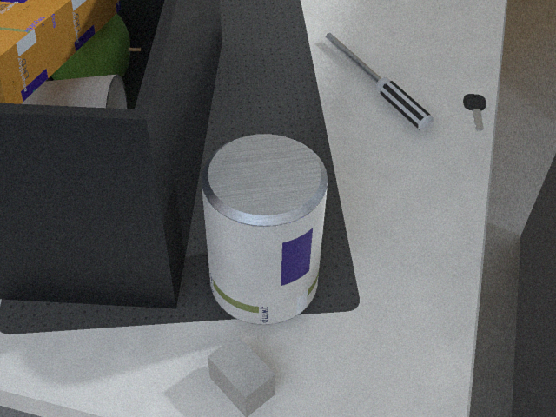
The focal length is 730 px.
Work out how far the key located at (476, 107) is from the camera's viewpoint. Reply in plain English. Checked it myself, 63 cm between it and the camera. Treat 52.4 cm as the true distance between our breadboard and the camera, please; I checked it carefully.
The key located at (476, 107) sits 63 cm from the camera.

